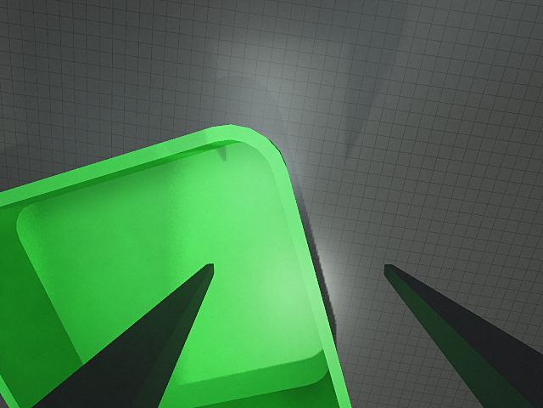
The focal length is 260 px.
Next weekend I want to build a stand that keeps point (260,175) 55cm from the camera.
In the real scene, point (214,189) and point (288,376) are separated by 15.3cm, point to point.
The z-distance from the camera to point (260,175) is 16.5cm.
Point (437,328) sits 7.2cm from the camera.
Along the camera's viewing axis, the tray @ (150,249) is 17.9cm out.
